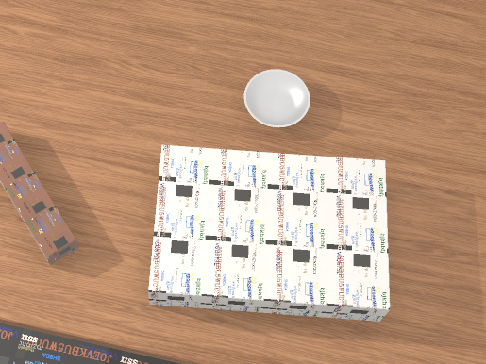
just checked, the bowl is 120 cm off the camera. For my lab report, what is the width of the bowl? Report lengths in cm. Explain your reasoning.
Depth ≈ 120.0 cm, as given
Edge pixels: (244, 98), (310, 98)
Size in pixels = 310 - 244 = 66 px
Focal length ≈ 860 px
Actual size = depth · size in pixels / focal length = 120.0 · 66 / 860 = 9.2 cm
